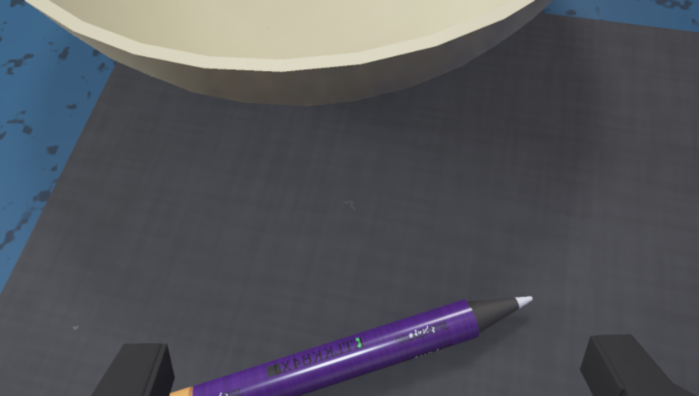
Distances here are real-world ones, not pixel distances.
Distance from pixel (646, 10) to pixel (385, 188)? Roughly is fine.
0.11m
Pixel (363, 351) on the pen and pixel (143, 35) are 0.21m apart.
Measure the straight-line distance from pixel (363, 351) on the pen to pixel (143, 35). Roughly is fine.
I get 0.21m.
